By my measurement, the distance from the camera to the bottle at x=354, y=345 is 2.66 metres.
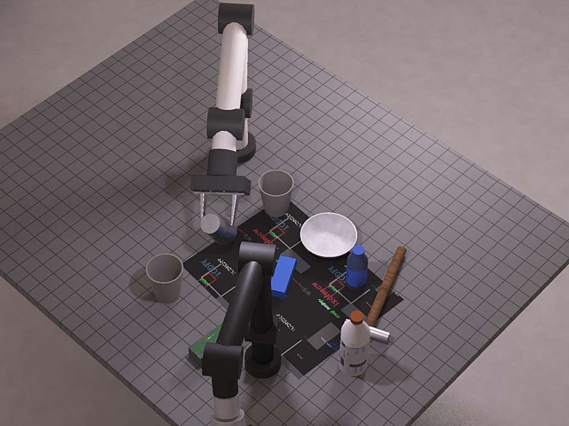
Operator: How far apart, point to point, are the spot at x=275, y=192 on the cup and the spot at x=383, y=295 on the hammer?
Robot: 0.43 metres
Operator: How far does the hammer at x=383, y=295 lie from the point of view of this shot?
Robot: 2.88 metres
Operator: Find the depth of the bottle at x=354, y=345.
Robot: 2.66 metres
